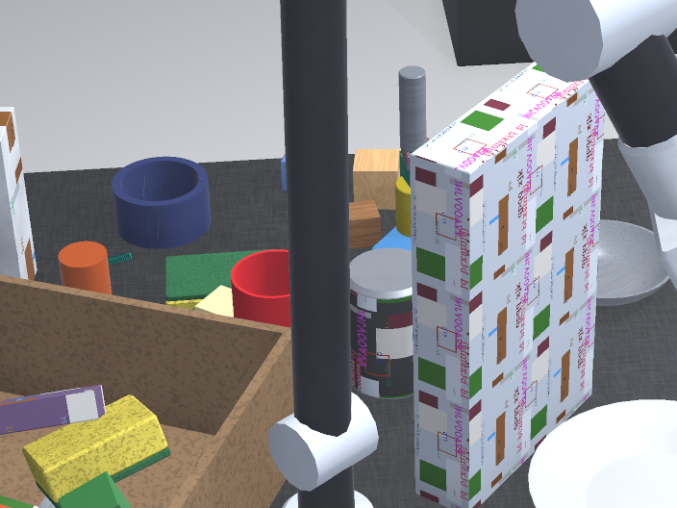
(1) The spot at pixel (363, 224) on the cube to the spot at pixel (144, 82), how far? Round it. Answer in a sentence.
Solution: The Euclidean distance from the spot at pixel (363, 224) on the cube to the spot at pixel (144, 82) measures 1.7 m.
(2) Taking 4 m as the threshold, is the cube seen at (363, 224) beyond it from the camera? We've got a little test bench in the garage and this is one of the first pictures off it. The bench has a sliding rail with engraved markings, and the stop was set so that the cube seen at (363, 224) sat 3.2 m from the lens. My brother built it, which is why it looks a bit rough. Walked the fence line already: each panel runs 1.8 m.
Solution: no
